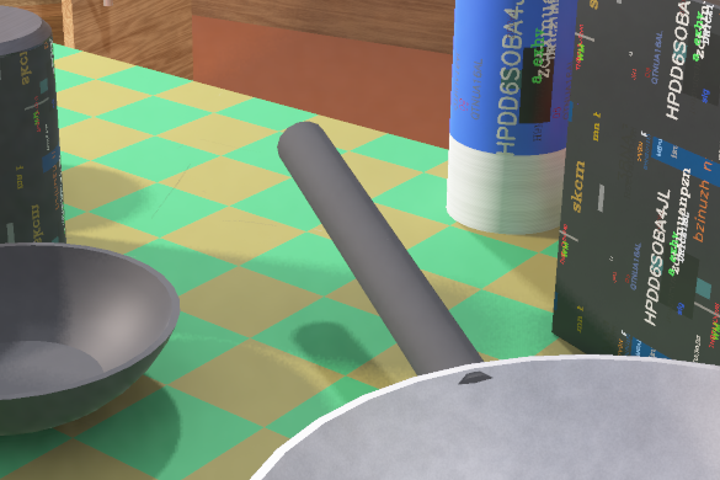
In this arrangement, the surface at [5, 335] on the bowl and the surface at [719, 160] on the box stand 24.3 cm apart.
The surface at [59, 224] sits 55.9 cm from the camera.
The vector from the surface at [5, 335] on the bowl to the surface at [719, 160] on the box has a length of 24.3 cm.
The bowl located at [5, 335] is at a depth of 50.4 cm.
